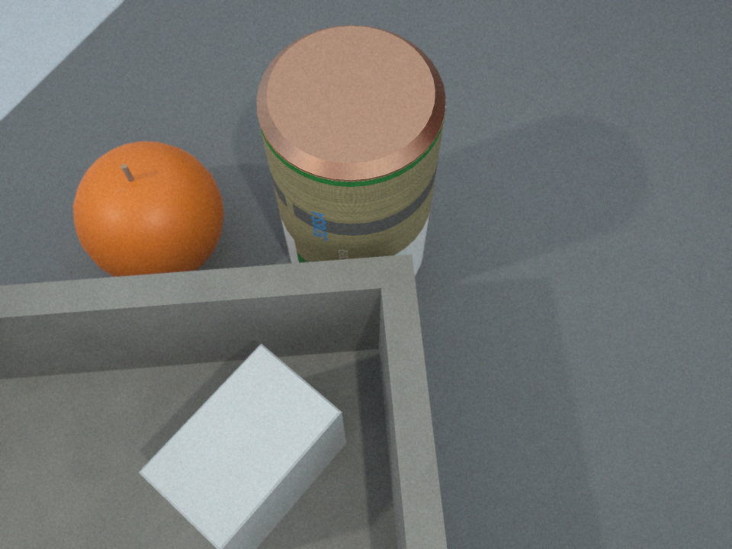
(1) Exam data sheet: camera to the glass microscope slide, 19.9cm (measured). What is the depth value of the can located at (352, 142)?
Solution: about 24.5cm
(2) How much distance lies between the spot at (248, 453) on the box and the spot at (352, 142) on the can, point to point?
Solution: about 11.5cm
